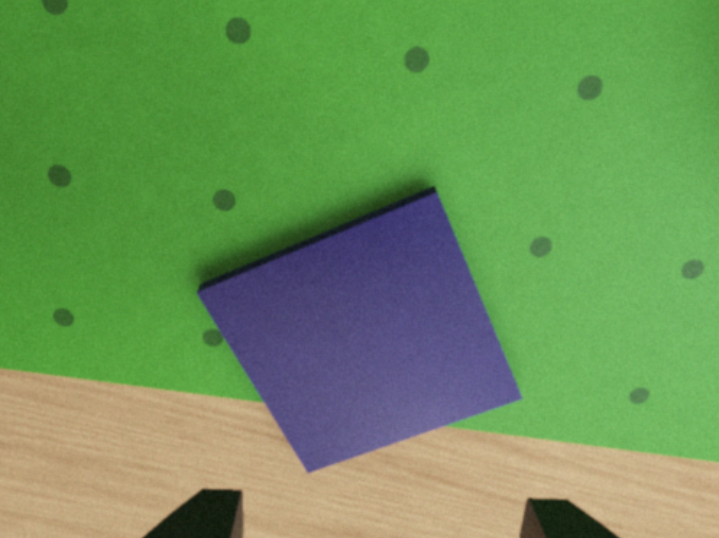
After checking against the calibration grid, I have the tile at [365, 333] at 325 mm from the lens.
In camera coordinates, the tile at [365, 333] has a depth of 325 mm.
